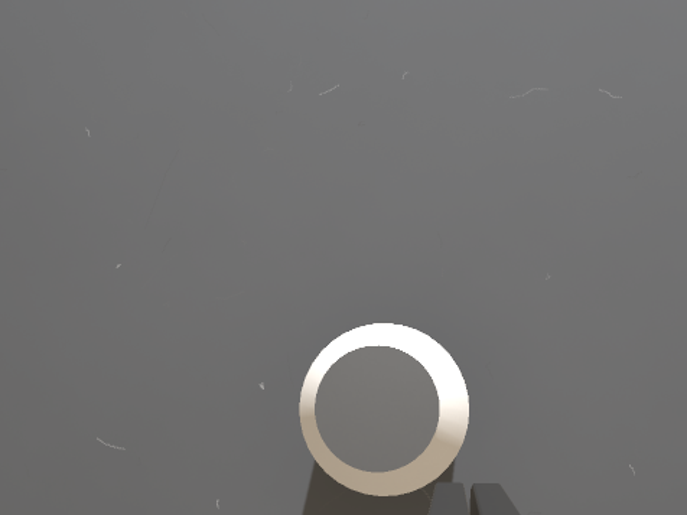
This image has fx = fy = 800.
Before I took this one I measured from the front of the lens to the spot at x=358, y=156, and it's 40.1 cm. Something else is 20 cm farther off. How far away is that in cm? 60.1 cm
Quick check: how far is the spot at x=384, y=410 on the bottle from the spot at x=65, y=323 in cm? 21.2 cm
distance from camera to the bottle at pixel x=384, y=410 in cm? 25.2 cm
